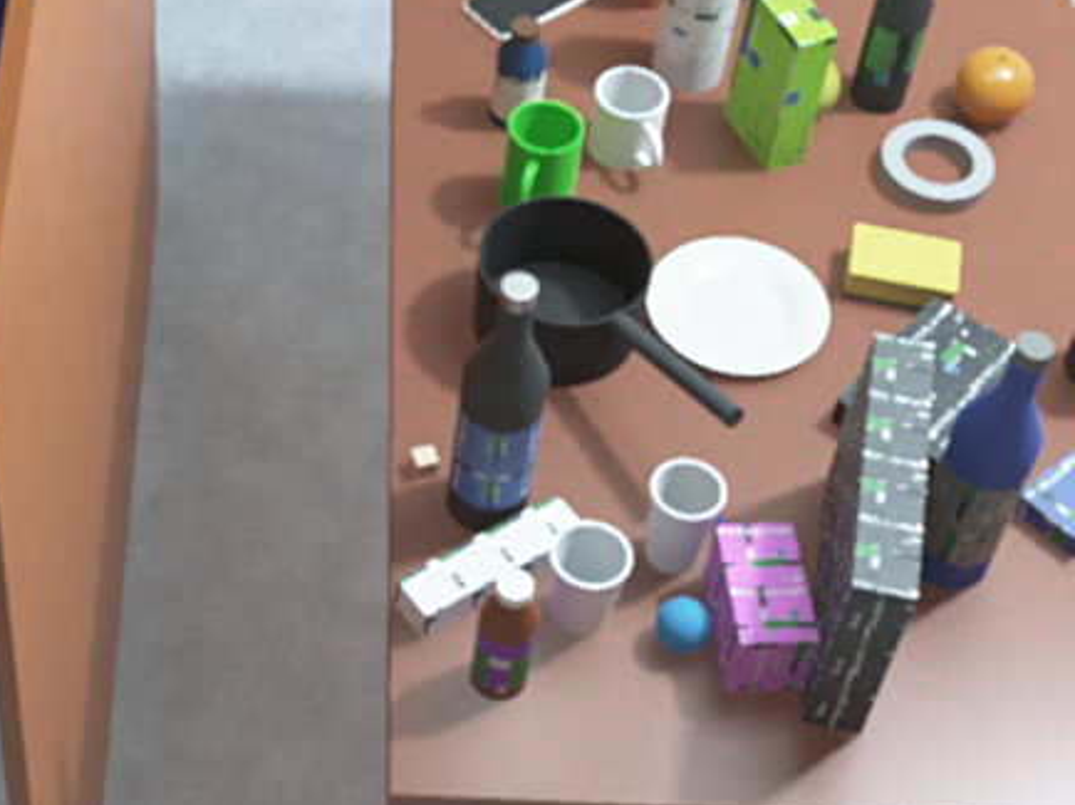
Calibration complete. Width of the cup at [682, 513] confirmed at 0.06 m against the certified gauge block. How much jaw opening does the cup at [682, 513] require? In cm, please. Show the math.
Physical size = 6.0 cm (from the question)
No estimate is needed, so the answer is 6.0 cm.
